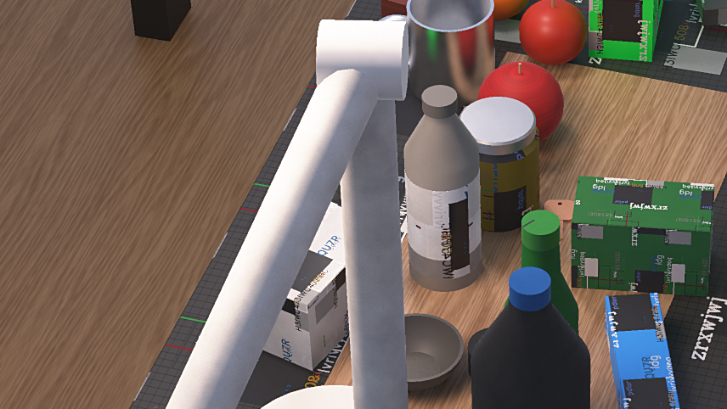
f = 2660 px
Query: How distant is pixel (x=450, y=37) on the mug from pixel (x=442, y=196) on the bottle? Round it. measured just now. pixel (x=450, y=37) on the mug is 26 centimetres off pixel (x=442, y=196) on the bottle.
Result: 26 centimetres
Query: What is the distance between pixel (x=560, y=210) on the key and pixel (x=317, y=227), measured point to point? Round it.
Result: About 72 centimetres
